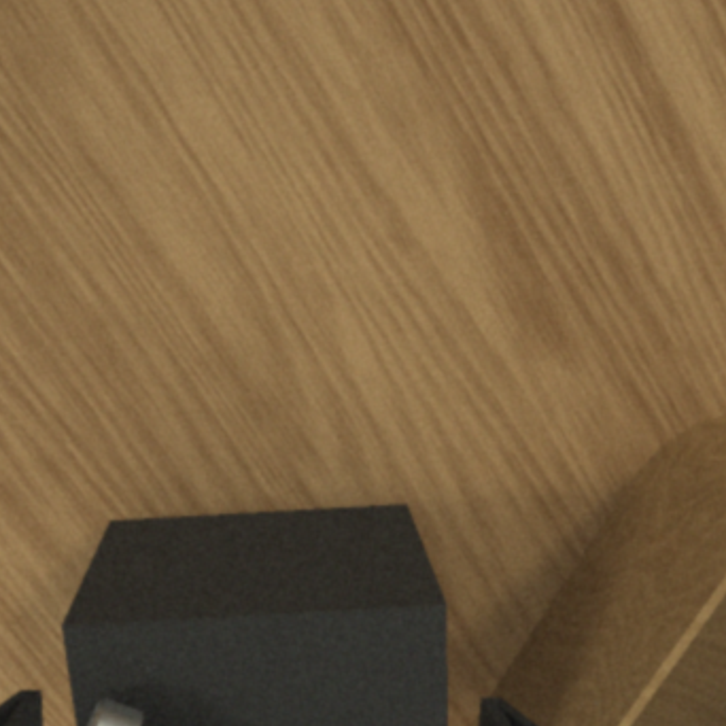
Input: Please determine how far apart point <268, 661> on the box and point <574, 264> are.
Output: 14.4 cm.
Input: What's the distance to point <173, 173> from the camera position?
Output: 25.1 cm.
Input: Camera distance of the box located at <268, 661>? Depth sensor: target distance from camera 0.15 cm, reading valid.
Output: That 0.15 cm doesn't fit this picture. I'd estimate 21.2 cm.
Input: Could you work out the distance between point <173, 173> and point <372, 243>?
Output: 6 cm.
